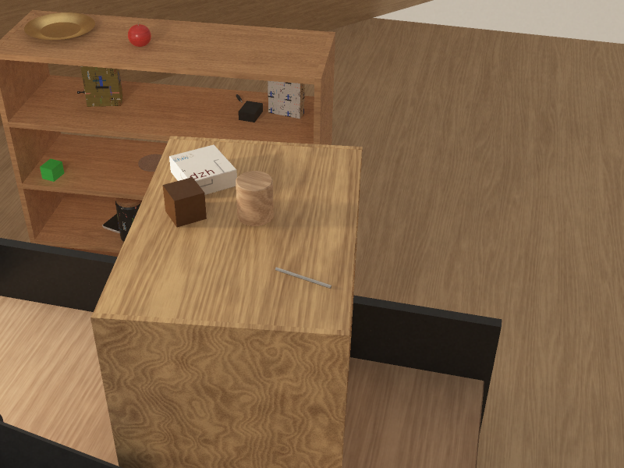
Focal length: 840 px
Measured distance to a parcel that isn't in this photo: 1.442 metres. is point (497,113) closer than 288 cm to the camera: nope
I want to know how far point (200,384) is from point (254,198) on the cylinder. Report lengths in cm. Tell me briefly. That's roughly 24.3 cm.
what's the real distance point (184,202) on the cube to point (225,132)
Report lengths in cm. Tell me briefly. 128.3 cm
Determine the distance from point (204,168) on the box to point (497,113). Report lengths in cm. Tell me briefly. It's about 329.1 cm.
